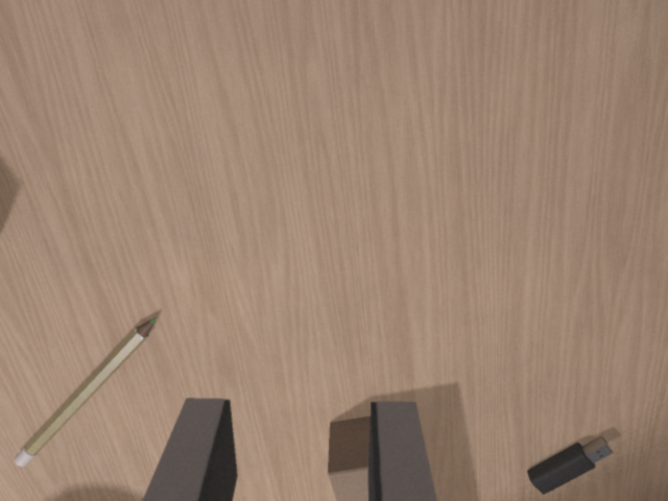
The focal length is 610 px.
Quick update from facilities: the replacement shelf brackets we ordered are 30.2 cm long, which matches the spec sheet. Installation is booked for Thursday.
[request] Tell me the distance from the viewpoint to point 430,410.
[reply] About 32 cm.
